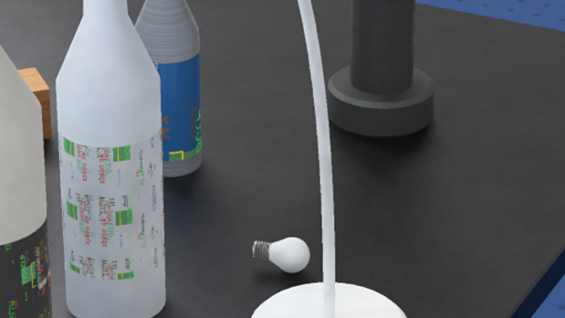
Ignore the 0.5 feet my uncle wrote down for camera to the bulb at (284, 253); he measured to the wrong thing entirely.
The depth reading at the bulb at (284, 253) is 5.5 feet.
